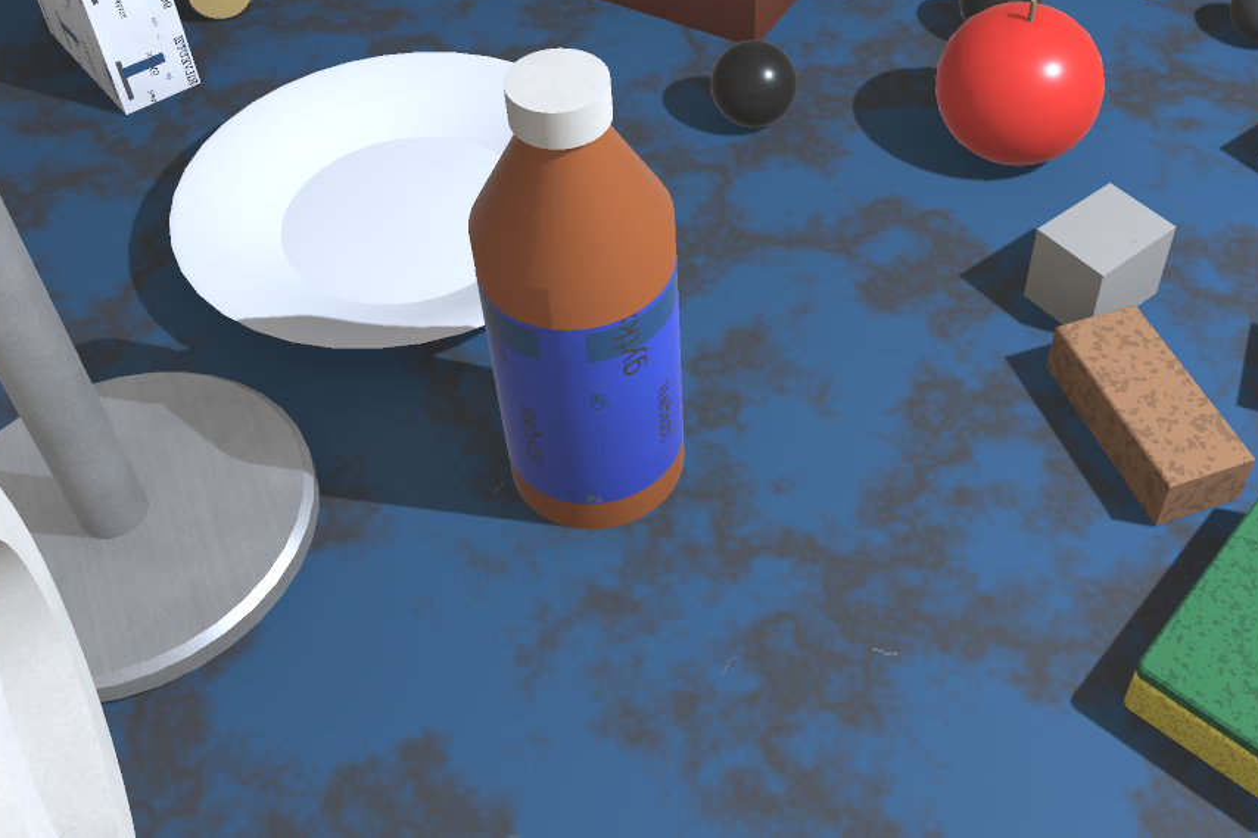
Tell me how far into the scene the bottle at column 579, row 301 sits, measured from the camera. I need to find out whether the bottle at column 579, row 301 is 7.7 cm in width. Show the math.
Actual size ~ 6.0 cm
Opposite edges: (479, 293), (676, 283)
Size in pixels = sqrt((676 - 479)**2 + (293 - 283)**2) = 197 px
Focal length ~ 1410 px
Distance = focal length * actual size / size in pixels = 1410 * 6.0 / 197 = 42.9 cm
